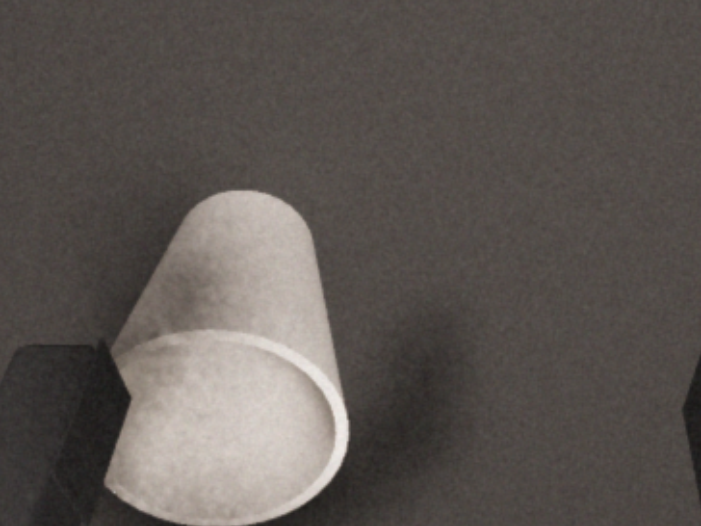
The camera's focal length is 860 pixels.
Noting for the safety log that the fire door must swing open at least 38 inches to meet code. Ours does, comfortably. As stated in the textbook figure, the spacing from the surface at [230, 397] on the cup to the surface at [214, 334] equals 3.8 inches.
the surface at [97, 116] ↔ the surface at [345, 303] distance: 5.6 inches
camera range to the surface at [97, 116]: 14.5 inches
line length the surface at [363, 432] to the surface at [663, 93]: 9.2 inches
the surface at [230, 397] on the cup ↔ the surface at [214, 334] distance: 3.8 inches
